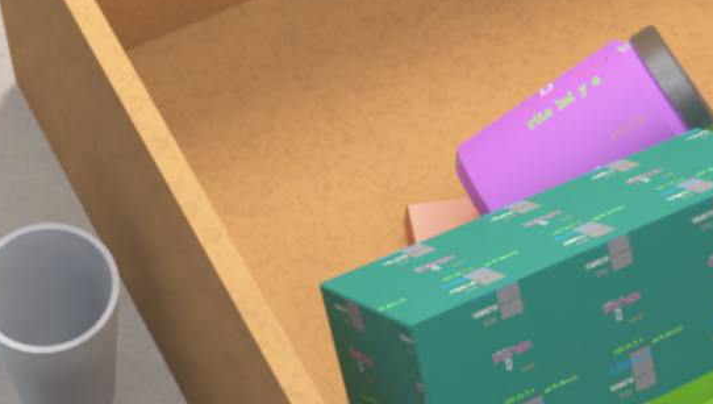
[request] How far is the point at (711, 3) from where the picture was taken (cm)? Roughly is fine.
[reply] 111cm
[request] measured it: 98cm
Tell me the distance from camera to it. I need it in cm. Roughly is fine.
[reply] 98cm
